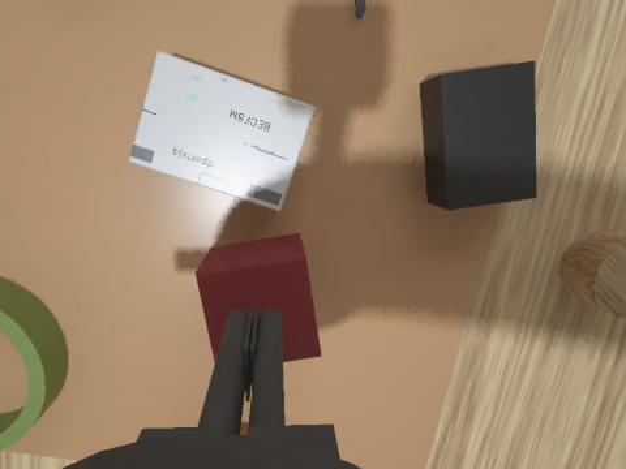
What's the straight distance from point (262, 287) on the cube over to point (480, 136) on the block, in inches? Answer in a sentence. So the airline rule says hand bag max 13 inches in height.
The Euclidean distance from point (262, 287) on the cube to point (480, 136) on the block measures 5 inches.

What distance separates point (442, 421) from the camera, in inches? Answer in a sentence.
In camera coordinates, point (442, 421) has a depth of 10 inches.

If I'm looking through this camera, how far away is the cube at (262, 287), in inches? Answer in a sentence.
The depth at the cube at (262, 287) is 7 inches.

